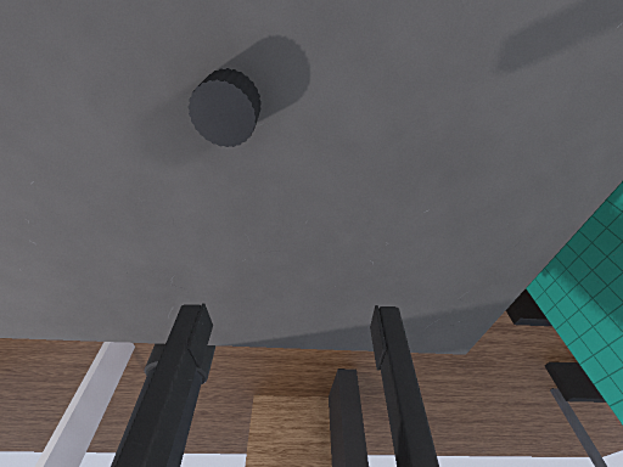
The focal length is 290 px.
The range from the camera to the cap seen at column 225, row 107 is 17.6 centimeters.
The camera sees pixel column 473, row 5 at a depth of 16.8 centimeters.
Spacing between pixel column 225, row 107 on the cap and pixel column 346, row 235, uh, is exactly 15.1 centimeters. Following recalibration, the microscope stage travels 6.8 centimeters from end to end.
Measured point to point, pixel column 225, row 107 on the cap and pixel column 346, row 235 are 15.1 centimeters apart.
